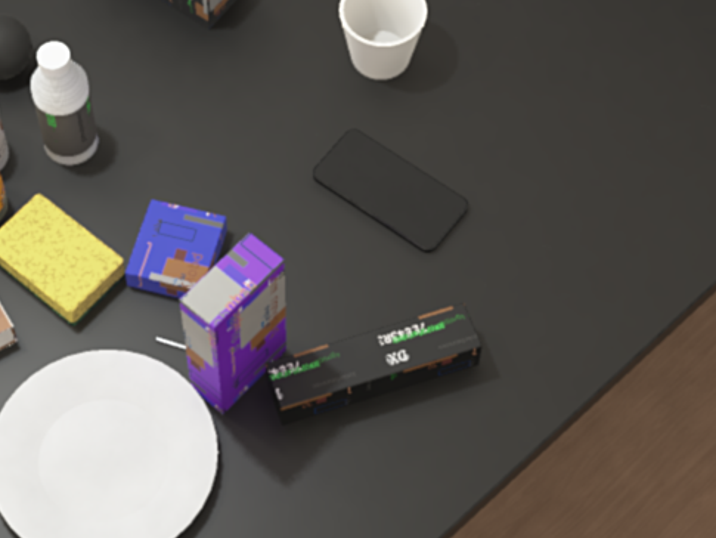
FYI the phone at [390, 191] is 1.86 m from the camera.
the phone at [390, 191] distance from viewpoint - 1.86 m
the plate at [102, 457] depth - 1.73 m
